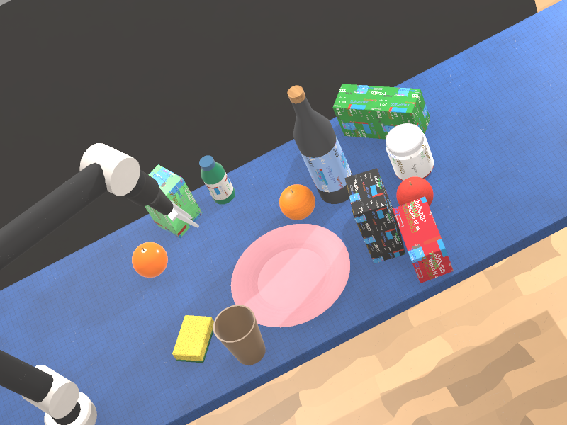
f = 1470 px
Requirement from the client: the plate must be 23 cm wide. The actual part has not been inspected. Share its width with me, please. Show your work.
Distance from the camera ≈ 282.9 cm
Opposite edges: (254, 315), (330, 230)
Span in pixels = √((330 - 254)² + (315 - 230)²) = 114 px
True span = distance from the camera · span in pixels / focal length = 282.9 · 114 / 1470 = 21.9 cm
